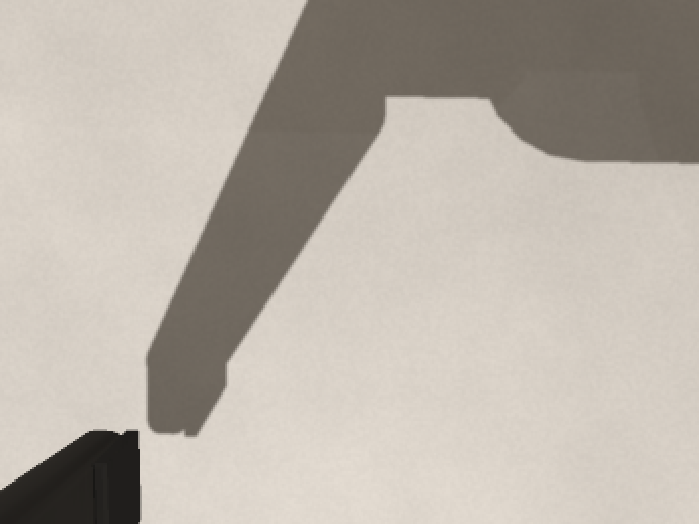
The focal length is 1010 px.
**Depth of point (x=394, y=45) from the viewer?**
approx. 6 inches

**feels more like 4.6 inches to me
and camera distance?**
approx. 6 inches

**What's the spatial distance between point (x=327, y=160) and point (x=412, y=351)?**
approx. 1.3 inches

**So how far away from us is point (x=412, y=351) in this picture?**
approx. 6.3 inches

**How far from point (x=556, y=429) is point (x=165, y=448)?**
approx. 2.5 inches

